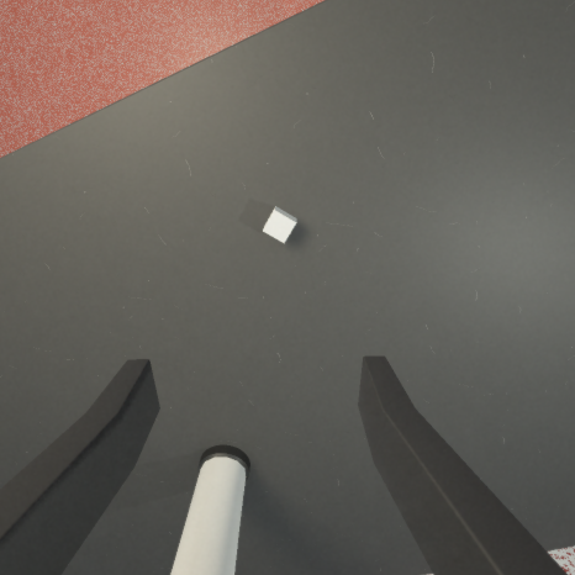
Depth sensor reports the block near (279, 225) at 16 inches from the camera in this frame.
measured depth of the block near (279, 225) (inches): 16
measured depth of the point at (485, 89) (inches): 14.6
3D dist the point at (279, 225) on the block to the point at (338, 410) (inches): 12.9
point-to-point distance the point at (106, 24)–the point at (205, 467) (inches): 53
